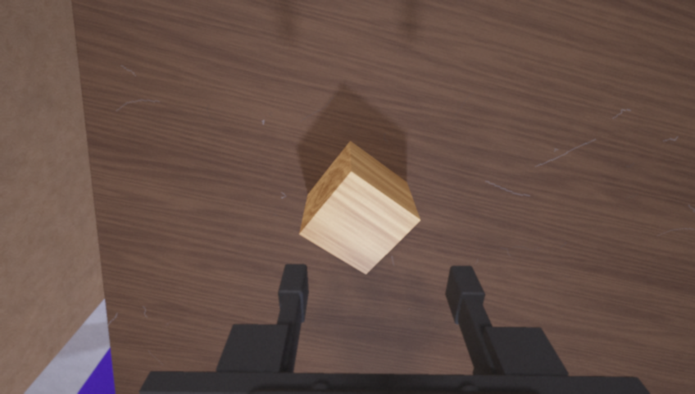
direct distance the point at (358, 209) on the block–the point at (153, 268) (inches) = 7
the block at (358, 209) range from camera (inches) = 7
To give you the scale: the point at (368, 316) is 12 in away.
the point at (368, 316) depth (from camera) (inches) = 12
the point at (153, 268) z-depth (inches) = 11
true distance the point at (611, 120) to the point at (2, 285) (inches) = 36
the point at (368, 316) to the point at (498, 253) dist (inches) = 5
